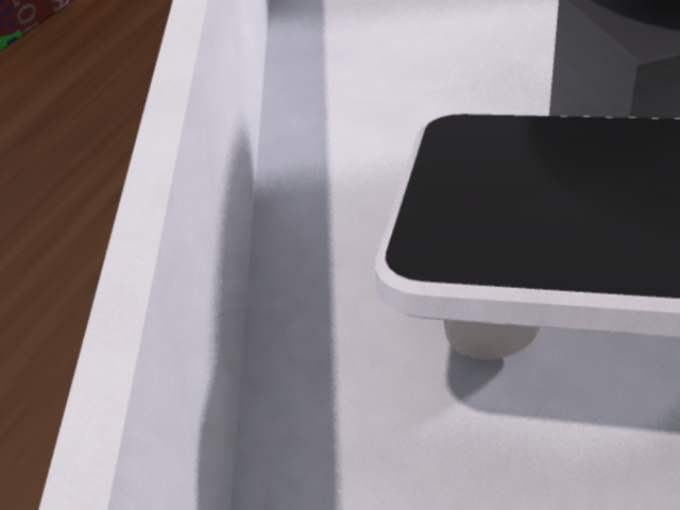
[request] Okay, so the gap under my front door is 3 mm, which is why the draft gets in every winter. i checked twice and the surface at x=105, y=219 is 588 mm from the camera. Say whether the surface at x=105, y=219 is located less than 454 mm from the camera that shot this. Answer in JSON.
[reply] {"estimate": false}
